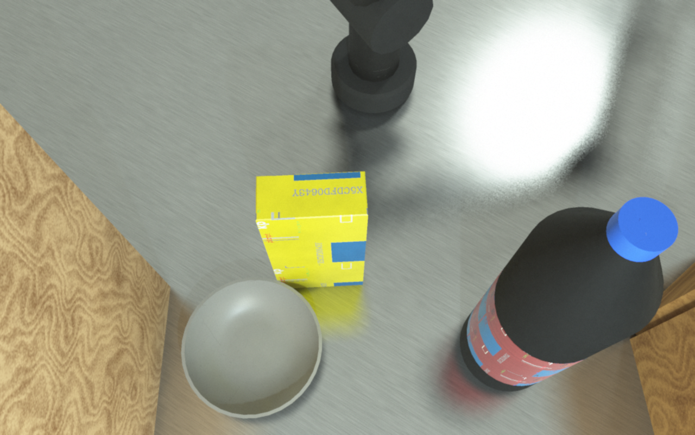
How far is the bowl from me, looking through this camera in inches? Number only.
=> 23.5
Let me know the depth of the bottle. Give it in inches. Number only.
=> 14.1
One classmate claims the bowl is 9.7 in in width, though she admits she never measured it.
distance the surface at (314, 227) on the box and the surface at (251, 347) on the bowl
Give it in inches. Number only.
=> 7.1
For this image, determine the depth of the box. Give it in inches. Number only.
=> 18.7
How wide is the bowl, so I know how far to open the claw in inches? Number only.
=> 5.1
